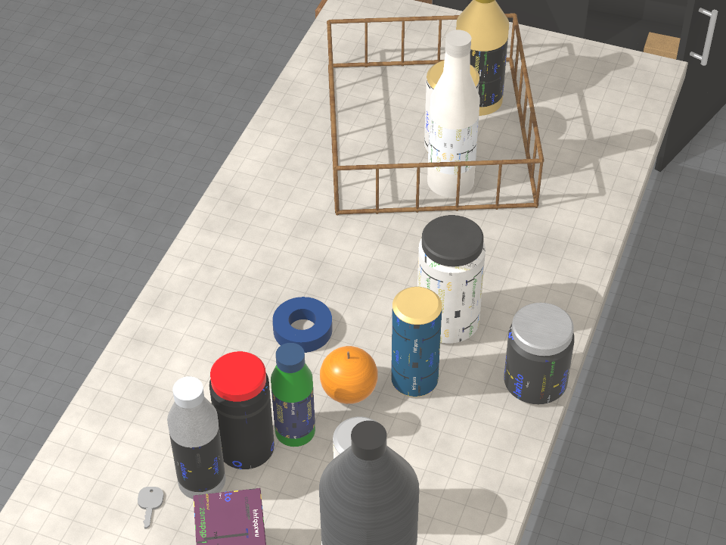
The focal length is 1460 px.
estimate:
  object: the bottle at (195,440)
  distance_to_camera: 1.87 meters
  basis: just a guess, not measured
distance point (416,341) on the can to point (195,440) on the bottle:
0.26 meters
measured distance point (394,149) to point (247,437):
0.53 meters
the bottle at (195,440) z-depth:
1.47 meters
